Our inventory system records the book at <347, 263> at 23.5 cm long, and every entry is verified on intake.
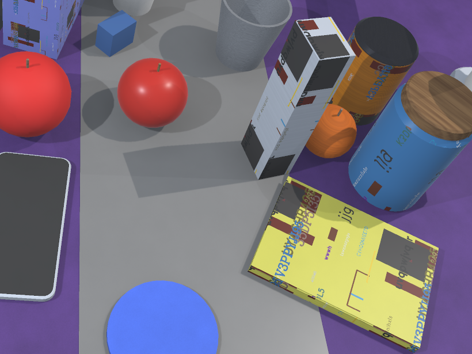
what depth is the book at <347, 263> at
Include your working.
True size = 23.5 cm (from the question)
Edge pixels: (267, 224), (428, 301)
Size in pixels = sqrt((428 - 267)^2 + (301 - 224)^2) = 178 px
Focal length: about 650 px
Distance from the camera = focal length * true size / size in pixels = 650 * 23.5 / 178 = 85.8 cm
